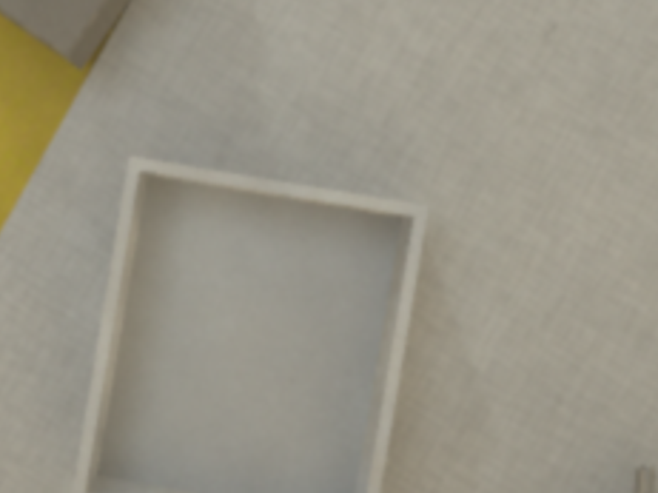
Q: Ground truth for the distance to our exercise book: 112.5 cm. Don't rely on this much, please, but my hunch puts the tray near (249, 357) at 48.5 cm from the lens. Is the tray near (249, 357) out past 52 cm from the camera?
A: No.
